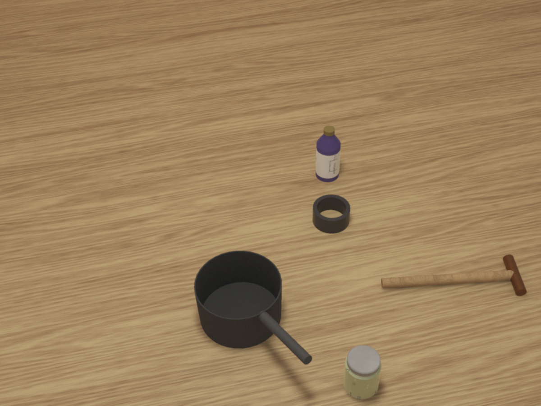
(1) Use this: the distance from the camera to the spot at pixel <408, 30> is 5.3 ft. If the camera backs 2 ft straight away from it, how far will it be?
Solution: 7.3 ft
